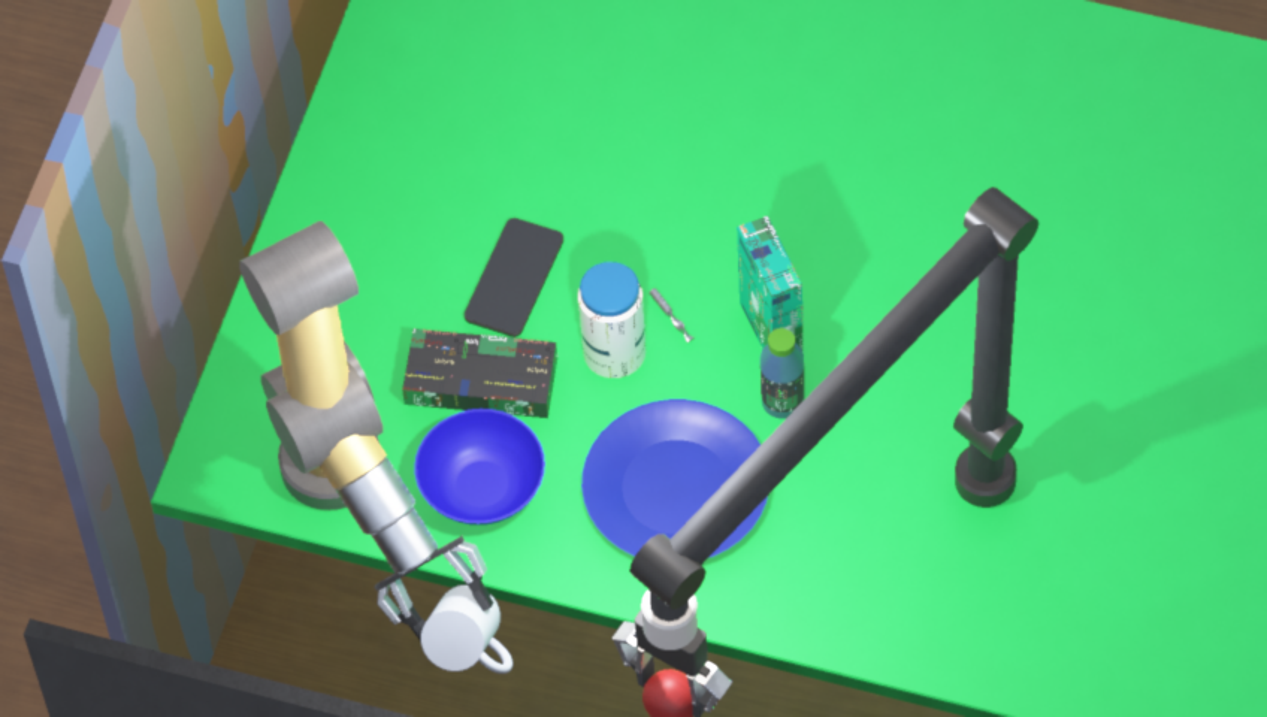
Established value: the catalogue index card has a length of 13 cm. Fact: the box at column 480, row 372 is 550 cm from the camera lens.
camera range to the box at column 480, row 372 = 550 cm
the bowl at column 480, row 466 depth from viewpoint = 547 cm
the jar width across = 7 cm
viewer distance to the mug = 519 cm
